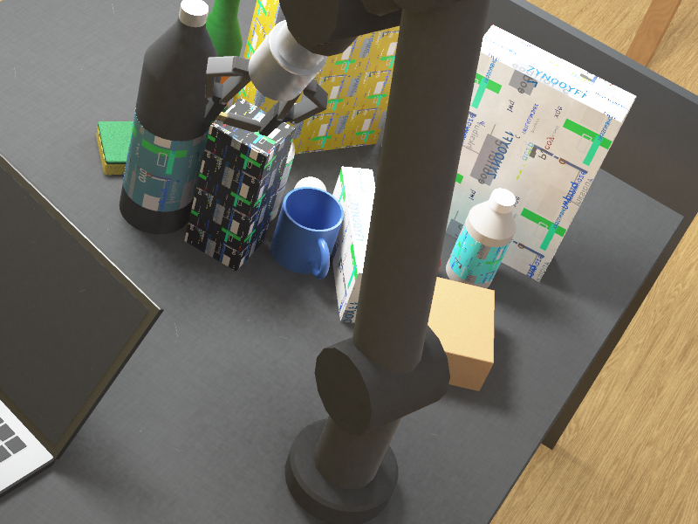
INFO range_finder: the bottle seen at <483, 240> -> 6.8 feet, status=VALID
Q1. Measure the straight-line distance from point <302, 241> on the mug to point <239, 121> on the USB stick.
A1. ~1 foot

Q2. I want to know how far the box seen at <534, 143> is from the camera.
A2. ~6.7 feet

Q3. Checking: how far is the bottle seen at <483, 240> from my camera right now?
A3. 6.8 feet

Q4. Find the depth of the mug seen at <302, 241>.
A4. ~6.7 feet

